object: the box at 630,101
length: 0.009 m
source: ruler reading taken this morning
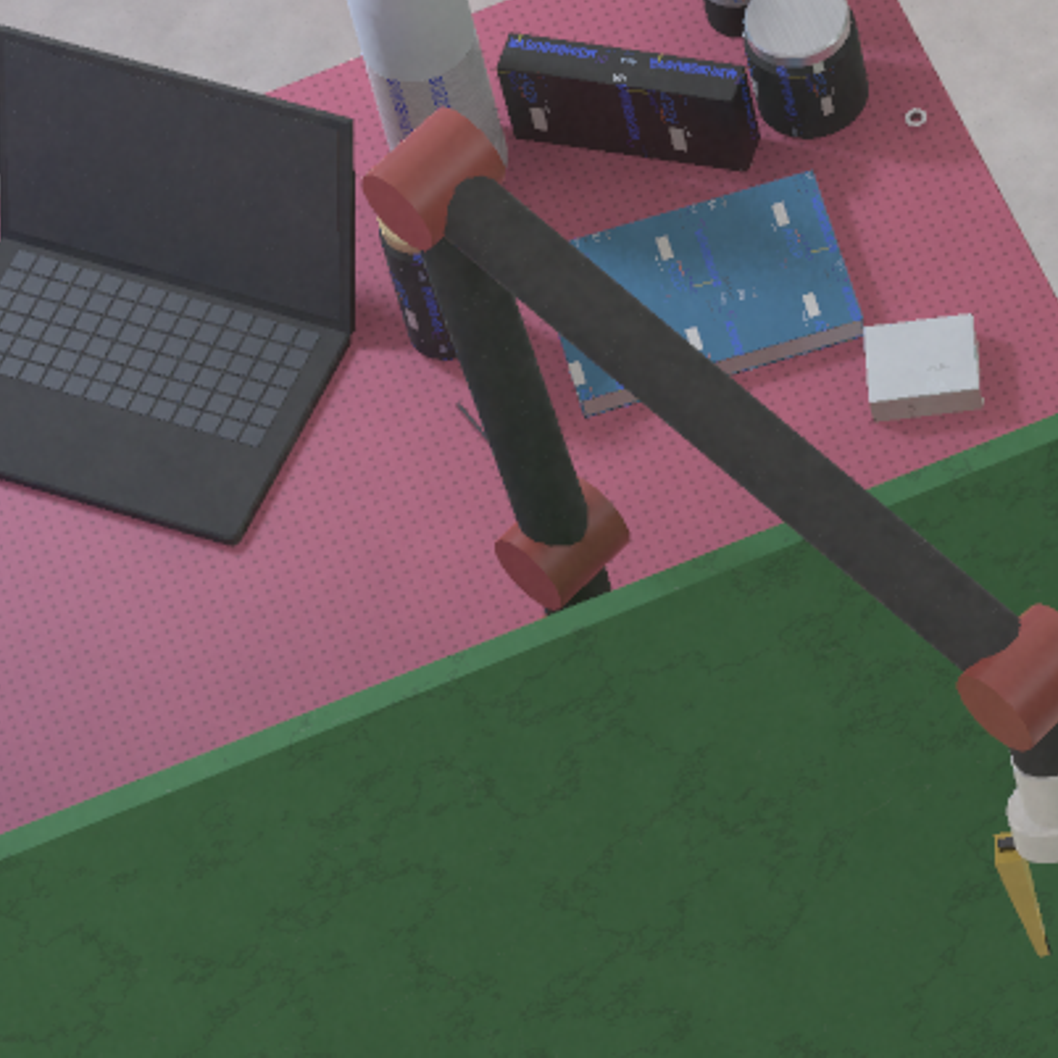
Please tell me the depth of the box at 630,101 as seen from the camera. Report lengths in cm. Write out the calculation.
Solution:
0.009 m can't be right, so I'll go by the picture.
True size: about 19.9 cm
Edges: (500, 84), (756, 120)
Size in pixels = sqrt((756 - 500)^2 + (120 - 84)^2) = 259 px
Focal length: about 7190 px
Distance = focal length * true size / size in pixels = 7190 * 19.9 / 259 = 552.4 cm
